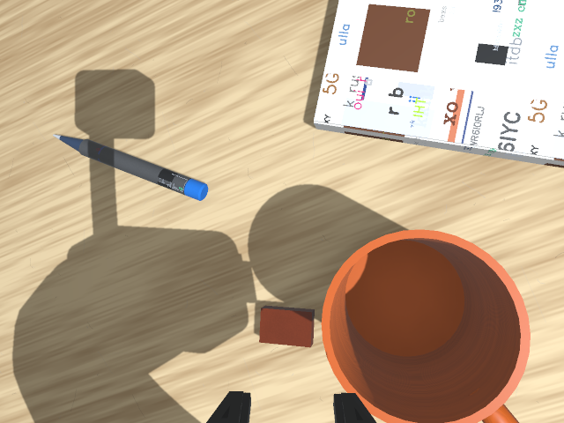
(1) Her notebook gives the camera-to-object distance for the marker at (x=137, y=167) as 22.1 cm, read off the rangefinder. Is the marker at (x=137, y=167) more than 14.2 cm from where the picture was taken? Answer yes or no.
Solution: Yes.
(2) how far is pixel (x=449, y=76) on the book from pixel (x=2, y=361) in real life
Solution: Approximately 27.7 cm.
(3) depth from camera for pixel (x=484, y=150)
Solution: Approximately 18.6 cm.
